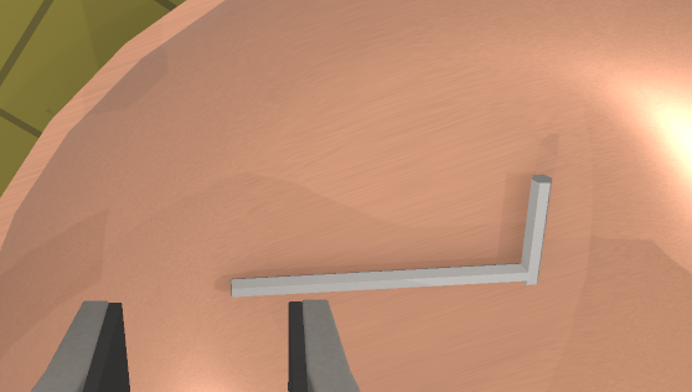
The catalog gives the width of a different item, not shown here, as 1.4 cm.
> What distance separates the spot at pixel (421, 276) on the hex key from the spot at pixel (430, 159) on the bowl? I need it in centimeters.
approx. 2.8 cm
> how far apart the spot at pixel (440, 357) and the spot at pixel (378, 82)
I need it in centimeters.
approx. 7.7 cm
